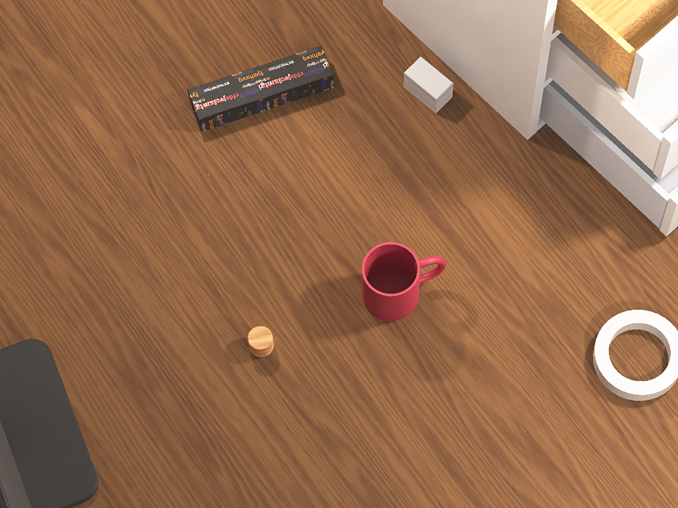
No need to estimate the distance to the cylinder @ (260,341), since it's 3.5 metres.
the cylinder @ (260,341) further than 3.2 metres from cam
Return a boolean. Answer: true
